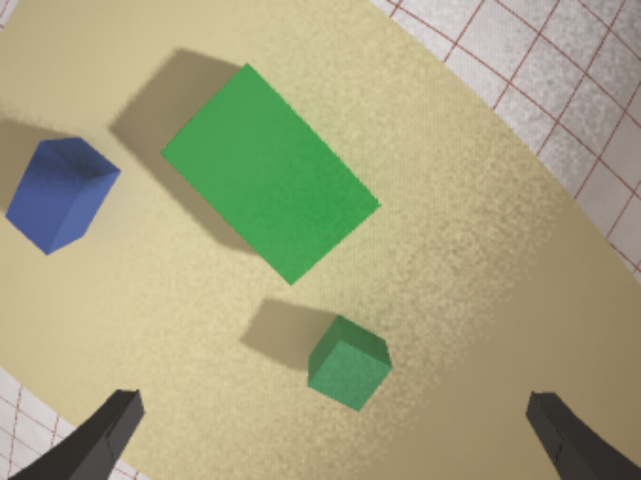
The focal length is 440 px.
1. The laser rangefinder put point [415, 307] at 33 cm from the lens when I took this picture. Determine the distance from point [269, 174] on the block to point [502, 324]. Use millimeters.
218
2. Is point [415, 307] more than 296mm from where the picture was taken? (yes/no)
yes
